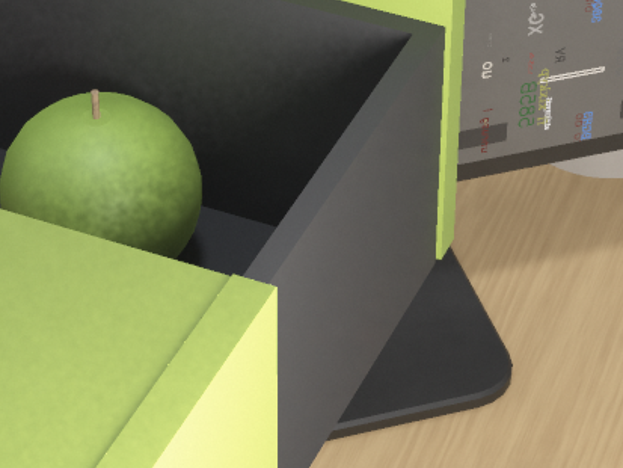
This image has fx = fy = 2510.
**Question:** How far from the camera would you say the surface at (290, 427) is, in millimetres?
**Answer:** 758 millimeters from the camera.

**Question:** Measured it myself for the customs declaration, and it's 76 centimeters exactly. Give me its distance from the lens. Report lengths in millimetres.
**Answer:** 760 millimeters from the camera.

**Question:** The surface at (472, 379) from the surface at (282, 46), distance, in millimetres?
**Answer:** 428 millimeters

